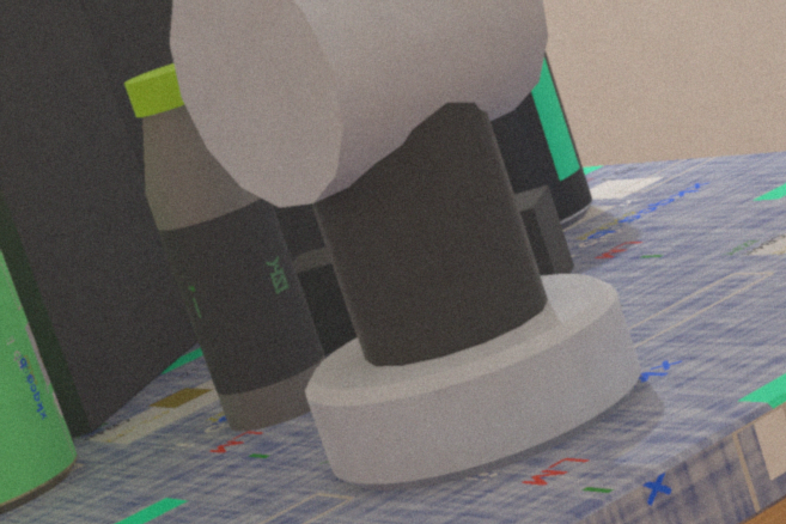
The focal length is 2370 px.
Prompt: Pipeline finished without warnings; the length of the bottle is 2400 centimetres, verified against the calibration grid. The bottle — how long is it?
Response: Roughly 13.8 centimetres. The 2400 centimetres figure must have the wrong number or unit.

